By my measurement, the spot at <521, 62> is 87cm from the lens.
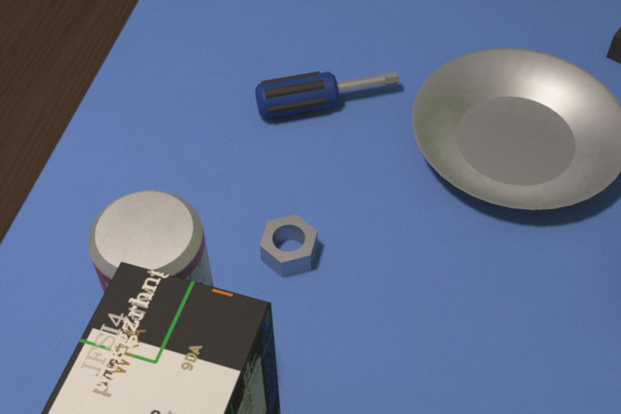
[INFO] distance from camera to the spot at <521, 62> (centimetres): 87
